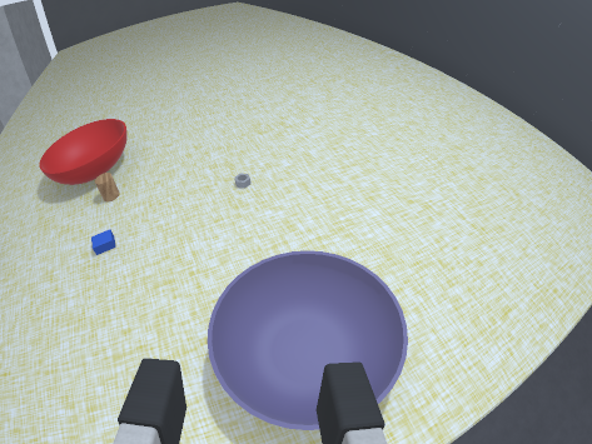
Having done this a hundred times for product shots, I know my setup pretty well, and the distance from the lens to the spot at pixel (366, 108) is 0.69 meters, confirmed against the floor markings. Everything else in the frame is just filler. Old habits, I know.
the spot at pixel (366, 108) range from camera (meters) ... 0.69
